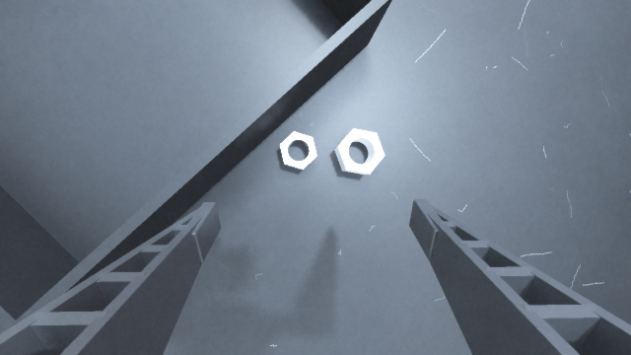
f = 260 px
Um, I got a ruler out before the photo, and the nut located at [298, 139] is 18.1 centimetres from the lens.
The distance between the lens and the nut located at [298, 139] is 18.1 centimetres.
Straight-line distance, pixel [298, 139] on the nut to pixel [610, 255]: 27.4 centimetres.
